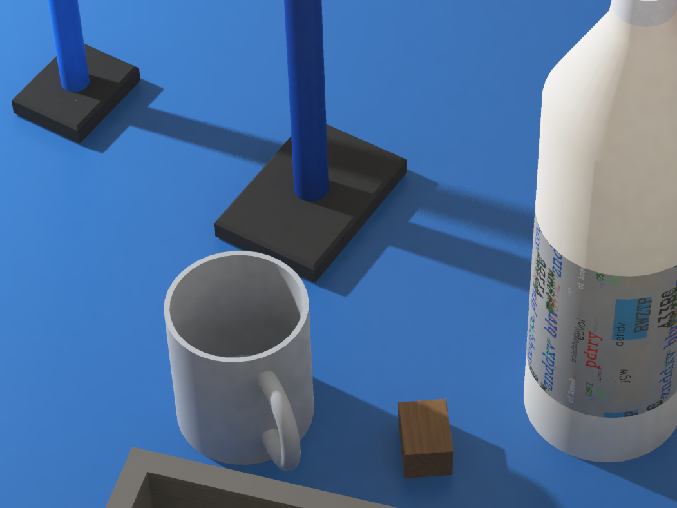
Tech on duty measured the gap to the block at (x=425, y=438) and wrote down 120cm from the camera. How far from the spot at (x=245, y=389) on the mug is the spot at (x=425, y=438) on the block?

10.1cm

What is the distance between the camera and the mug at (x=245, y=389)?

117cm

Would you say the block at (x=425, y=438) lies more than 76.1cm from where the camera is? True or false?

true

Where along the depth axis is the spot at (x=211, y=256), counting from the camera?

119.8cm

